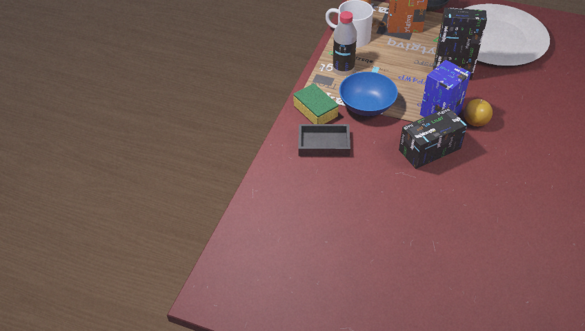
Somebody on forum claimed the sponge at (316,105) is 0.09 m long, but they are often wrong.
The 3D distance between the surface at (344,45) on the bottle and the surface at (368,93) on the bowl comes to 0.13 m.
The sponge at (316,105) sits 1.42 m from the camera.
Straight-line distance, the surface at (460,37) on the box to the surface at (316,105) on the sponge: 0.37 m.
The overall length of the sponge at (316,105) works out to 0.1 m.
